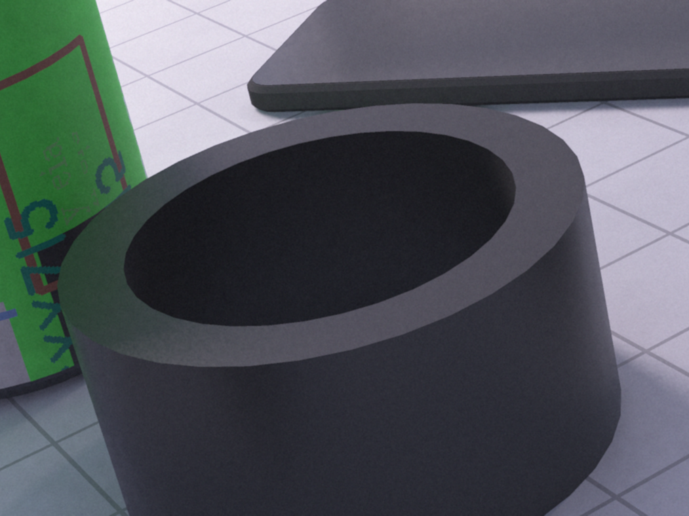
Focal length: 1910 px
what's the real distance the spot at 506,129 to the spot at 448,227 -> About 2.8 centimetres, straight-line.
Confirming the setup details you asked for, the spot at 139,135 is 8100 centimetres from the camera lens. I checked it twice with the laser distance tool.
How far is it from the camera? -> It looks closer to 54.5 centimetres, so I'd double-check that 8100 centimetres.
